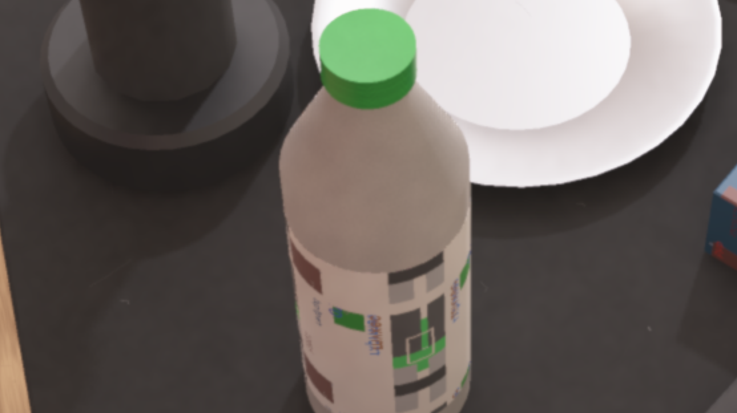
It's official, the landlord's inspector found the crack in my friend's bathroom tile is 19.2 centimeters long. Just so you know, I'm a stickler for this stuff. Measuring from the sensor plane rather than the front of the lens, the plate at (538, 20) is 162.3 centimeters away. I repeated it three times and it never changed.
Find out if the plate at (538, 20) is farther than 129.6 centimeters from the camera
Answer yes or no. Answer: yes
